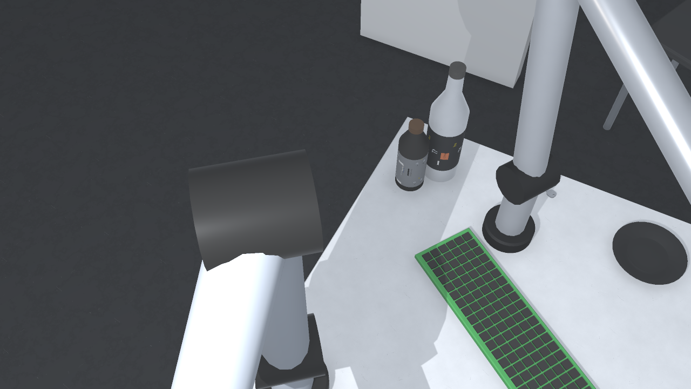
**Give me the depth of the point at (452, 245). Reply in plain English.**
The point at (452, 245) is at a depth of 131 centimeters.

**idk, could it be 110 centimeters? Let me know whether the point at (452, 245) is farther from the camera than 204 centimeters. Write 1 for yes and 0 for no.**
0

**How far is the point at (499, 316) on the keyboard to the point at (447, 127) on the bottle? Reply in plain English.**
Going straight from the point at (499, 316) on the keyboard to the point at (447, 127) on the bottle covers 37 centimeters.

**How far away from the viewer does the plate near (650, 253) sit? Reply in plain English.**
Seen from the camera, the plate near (650, 253) lies at a depth of 131 centimeters.

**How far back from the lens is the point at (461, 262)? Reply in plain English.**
The scene depth at the point at (461, 262) is 129 centimeters.

